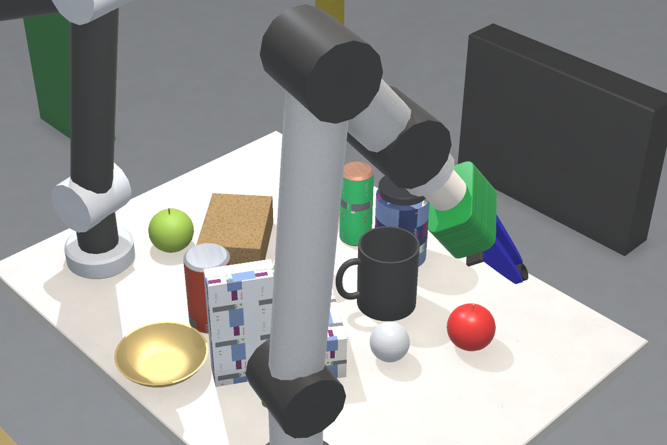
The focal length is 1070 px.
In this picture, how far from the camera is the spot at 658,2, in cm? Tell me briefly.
Somewhere near 399.1 centimeters.

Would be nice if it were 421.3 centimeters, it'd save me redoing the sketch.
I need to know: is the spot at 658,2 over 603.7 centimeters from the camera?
no

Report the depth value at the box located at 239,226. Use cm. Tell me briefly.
I'd estimate 168.9 centimeters.

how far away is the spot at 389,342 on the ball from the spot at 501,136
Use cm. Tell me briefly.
About 148.7 centimeters apart.

